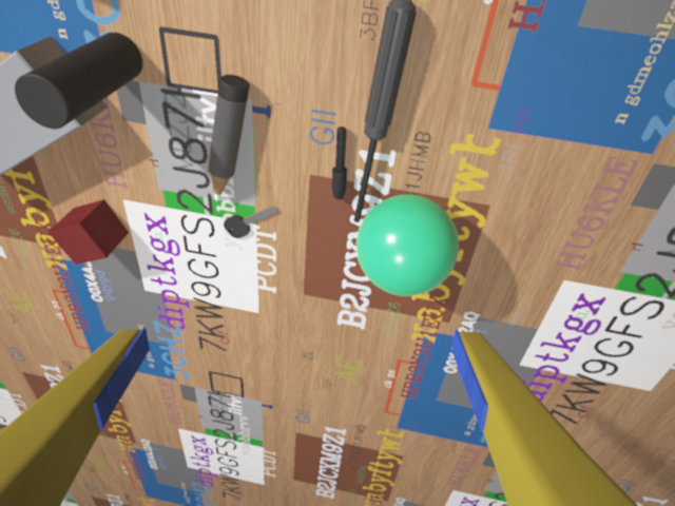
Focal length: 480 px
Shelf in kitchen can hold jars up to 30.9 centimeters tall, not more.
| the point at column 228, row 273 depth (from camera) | 41.4 centimeters. |
